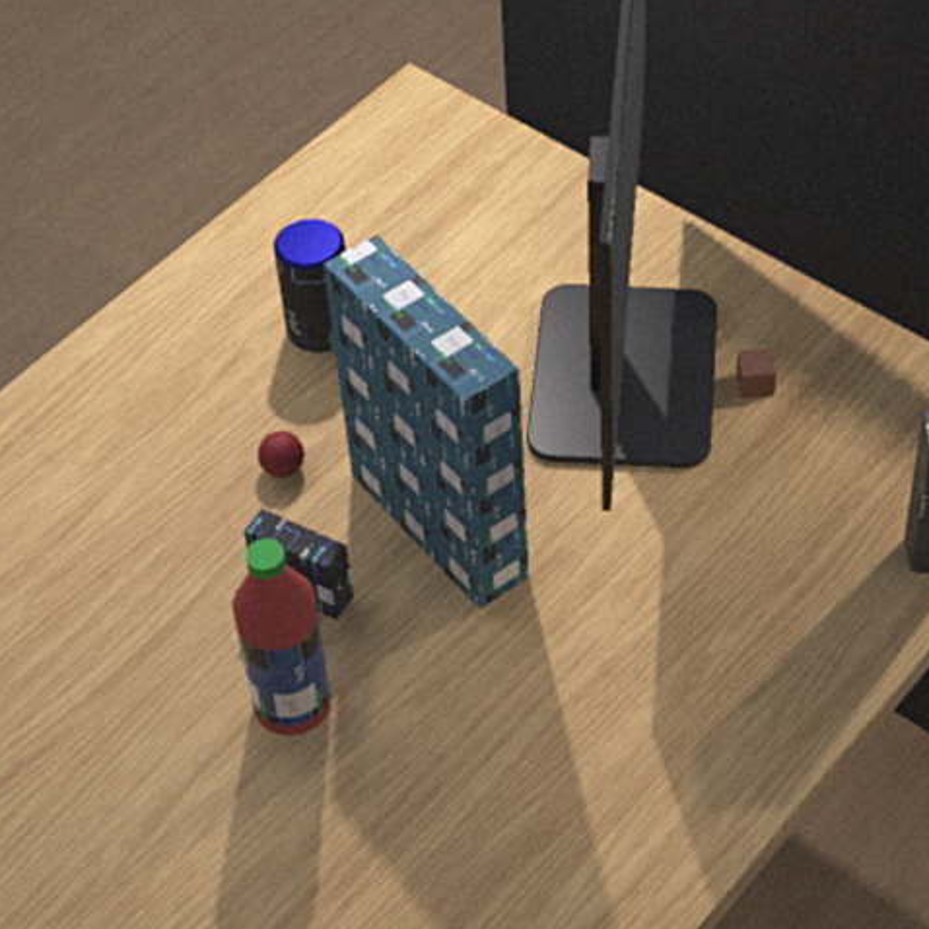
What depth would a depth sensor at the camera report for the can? 2.18 m.
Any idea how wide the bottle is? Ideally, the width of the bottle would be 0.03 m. 0.06 m.
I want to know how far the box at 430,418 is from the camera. 1.93 m.
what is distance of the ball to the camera 2.13 m.
